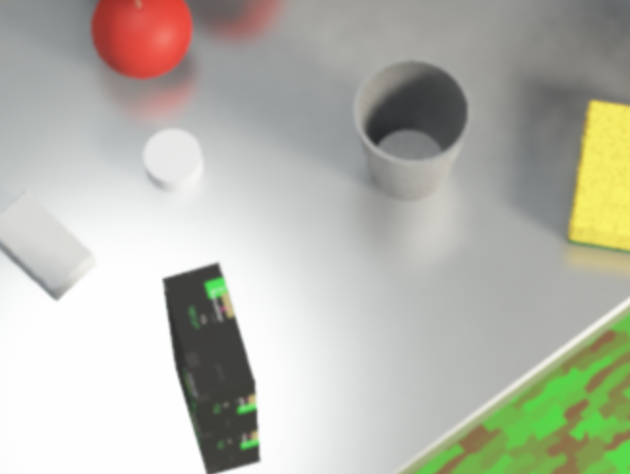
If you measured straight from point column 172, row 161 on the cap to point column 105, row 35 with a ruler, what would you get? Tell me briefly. Just about 10 centimetres.
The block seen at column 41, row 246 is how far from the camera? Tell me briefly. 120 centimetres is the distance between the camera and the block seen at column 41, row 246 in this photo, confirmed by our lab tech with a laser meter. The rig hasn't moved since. That's given as 120 centimetres.
